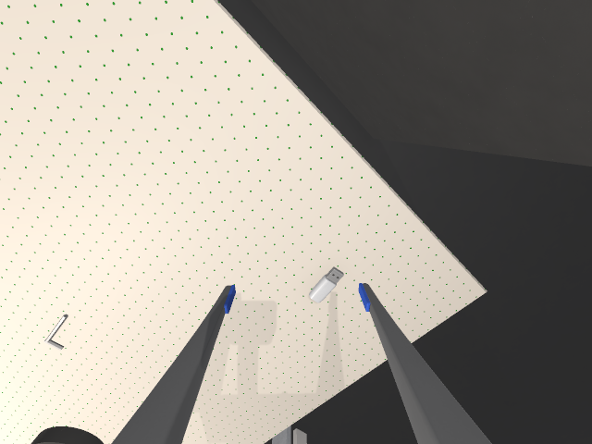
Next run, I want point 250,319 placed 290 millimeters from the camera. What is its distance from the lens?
Approx. 254 millimeters
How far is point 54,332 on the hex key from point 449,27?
Approx. 538 millimeters
